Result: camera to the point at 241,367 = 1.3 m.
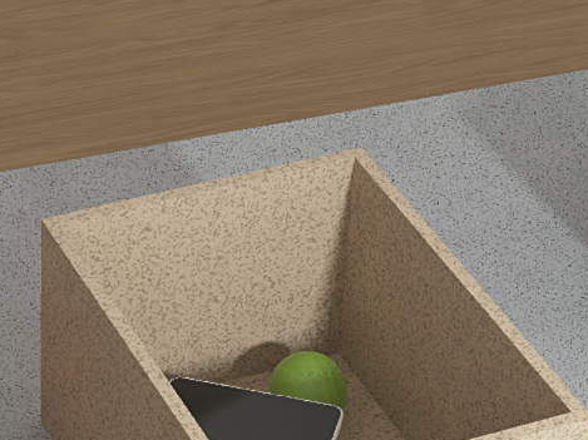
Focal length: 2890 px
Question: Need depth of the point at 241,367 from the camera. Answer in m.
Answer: 1.3

